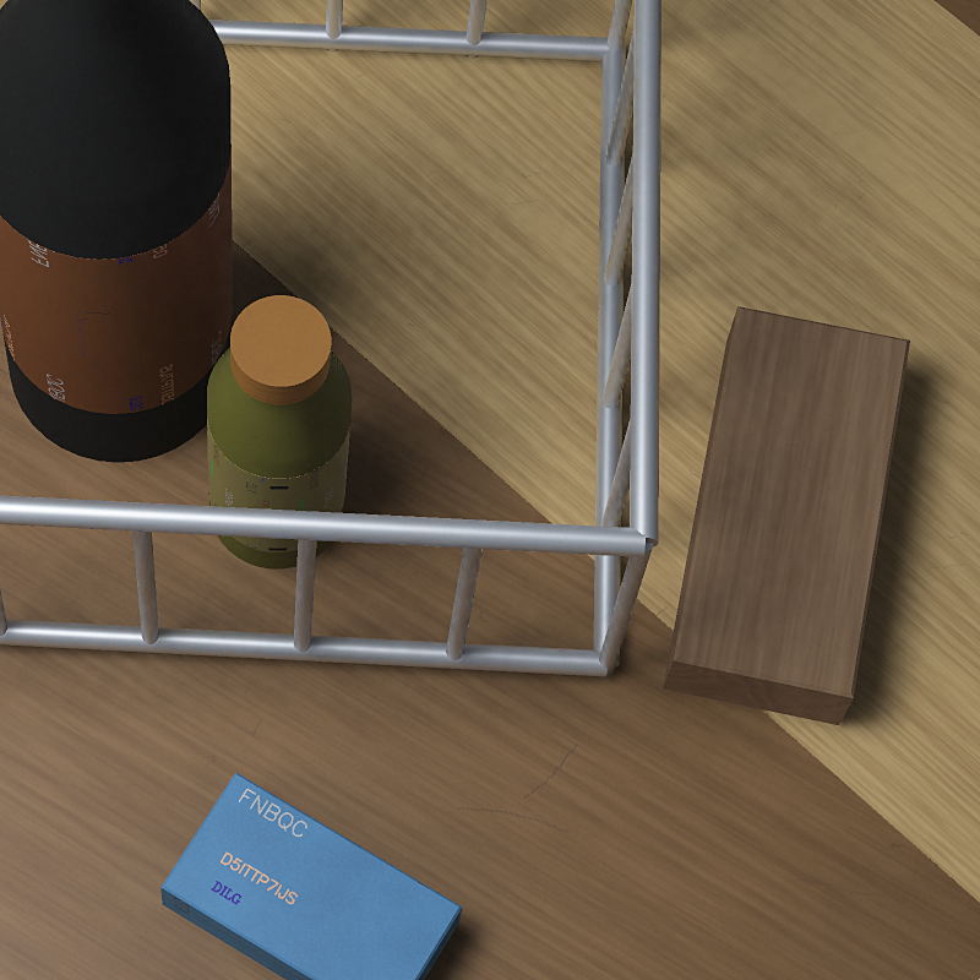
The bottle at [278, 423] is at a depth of 96.5 centimetres.
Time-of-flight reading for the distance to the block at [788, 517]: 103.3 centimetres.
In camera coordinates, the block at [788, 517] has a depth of 103.3 centimetres.
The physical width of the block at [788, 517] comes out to 5.8 centimetres.
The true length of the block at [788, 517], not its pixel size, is 13.1 centimetres.
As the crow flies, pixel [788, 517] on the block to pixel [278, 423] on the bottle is 18.2 centimetres.
